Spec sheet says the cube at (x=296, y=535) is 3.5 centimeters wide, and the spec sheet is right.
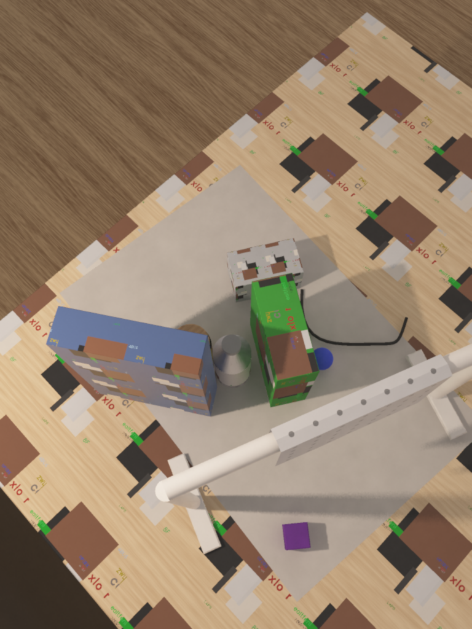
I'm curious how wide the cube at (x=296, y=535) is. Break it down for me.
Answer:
True size ~ 3.5 cm (given)
So the width is 3.5 cm.
